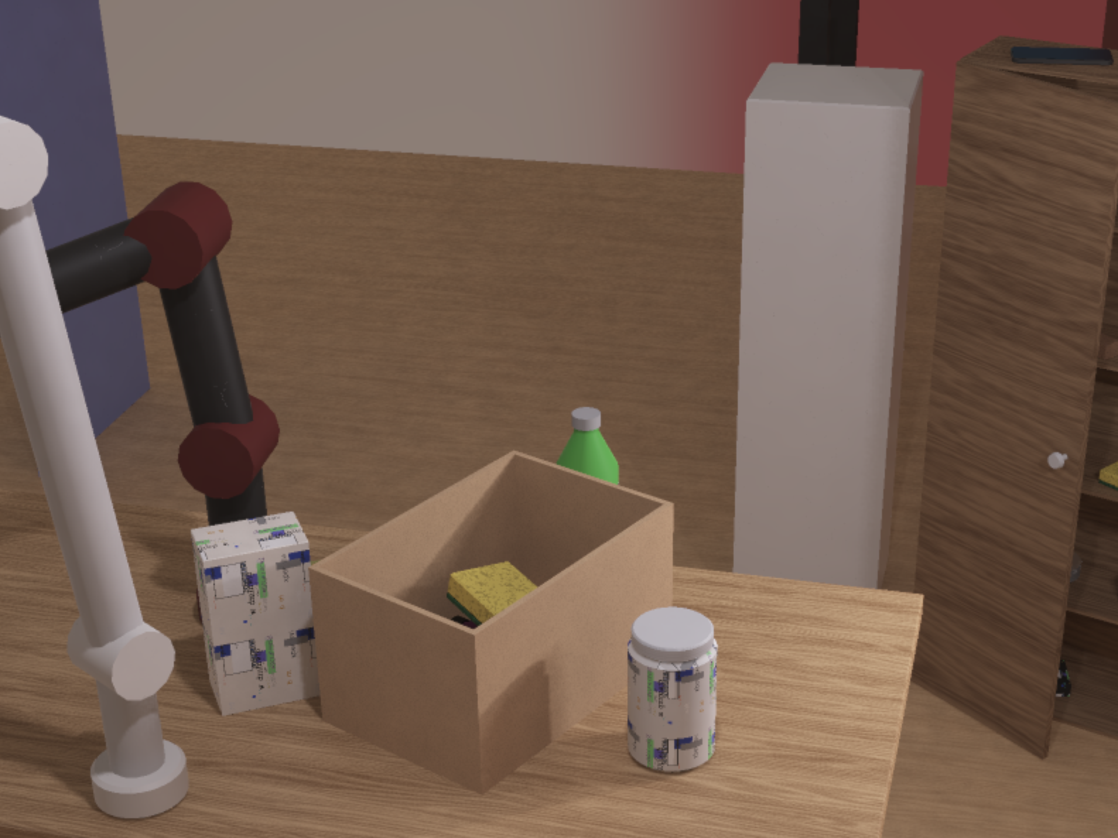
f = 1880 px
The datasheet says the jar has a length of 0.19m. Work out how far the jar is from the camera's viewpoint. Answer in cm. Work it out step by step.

True span = 19.0 cm (from the question)
Endpoints: (672, 608), (672, 772)
Apparent span = 772 − 608 = 164 px
Depth = focal length × true span ÷ apparent span = 1880 × 19.0 ÷ 164 = 217.8 cm
